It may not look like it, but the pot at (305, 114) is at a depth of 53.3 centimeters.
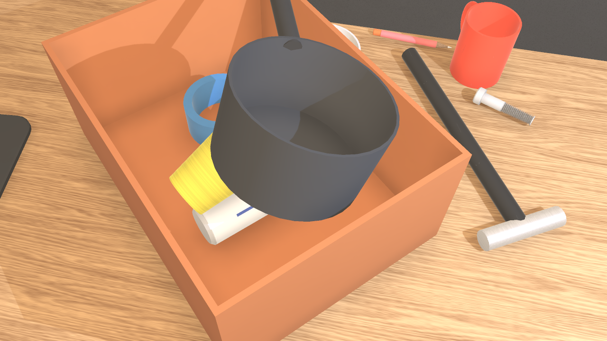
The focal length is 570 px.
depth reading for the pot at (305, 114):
53.3 centimeters.
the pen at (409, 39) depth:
74.1 centimeters.
